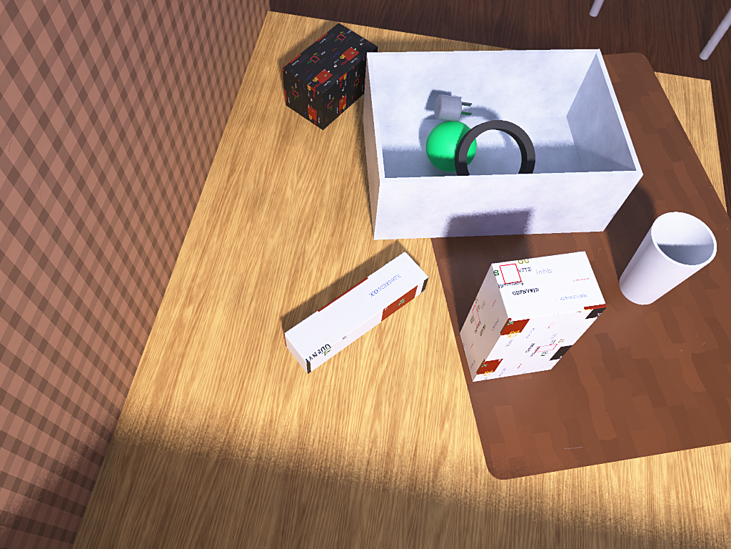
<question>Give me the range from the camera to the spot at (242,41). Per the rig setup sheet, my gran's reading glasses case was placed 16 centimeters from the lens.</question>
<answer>87.7 centimeters</answer>
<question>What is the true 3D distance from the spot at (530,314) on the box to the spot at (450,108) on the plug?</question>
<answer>33.2 centimeters</answer>
